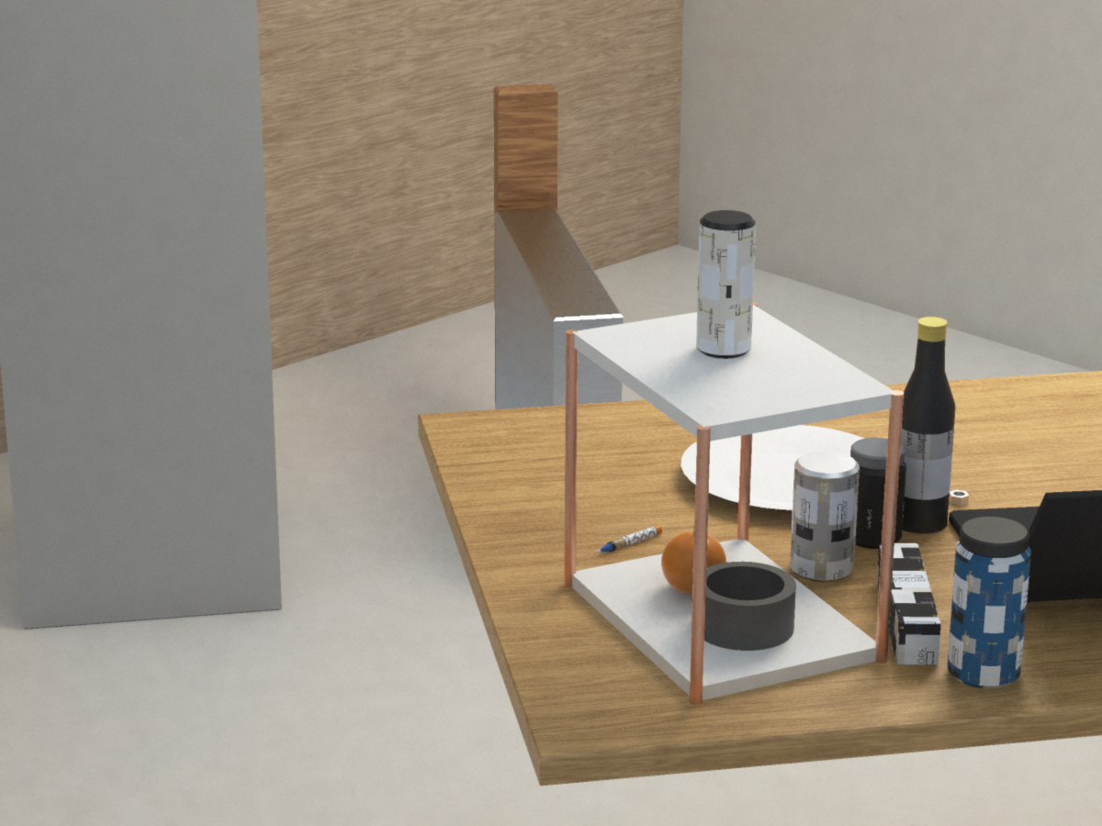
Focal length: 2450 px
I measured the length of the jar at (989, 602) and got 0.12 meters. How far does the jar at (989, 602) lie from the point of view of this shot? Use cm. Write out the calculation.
True size ~ 12.0 cm, as given
Edge pixels: (981, 688), (996, 517)
Apparent size = sqrt((996 - 981)**2 + (688 - 517)**2) = 172 px
Distance from the camera = focal length * true size / apparent size = 2450 * 12.0 / 172 = 170.9 cm
